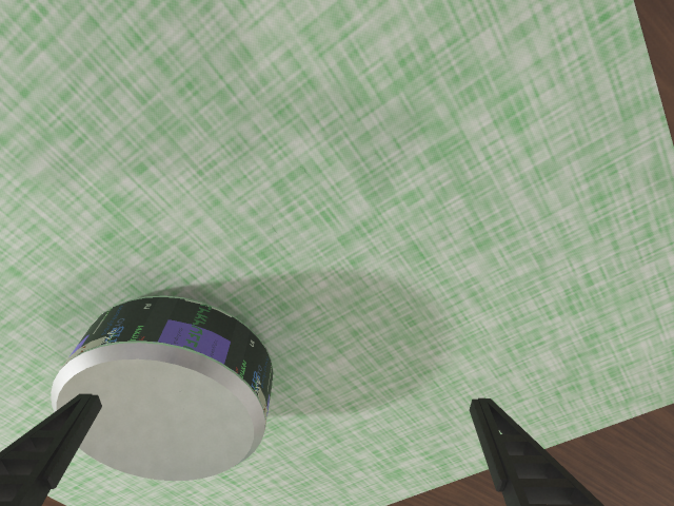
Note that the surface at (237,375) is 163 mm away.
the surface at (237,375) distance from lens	163 mm
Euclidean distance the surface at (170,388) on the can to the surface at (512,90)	159 mm
